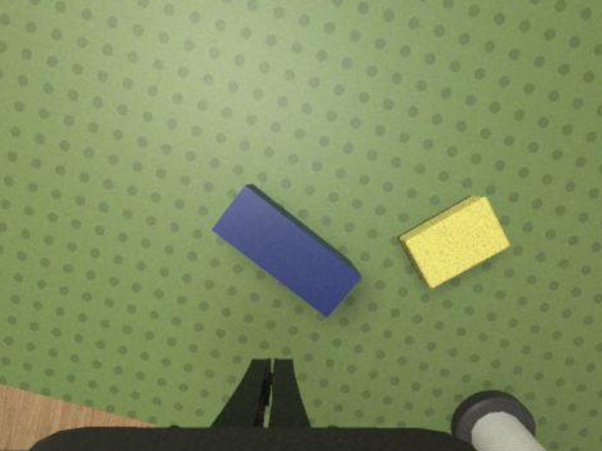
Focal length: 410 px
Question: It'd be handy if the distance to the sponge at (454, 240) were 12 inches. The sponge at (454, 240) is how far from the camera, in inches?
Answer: 16.1 inches

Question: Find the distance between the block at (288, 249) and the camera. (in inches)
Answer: 14.7 inches

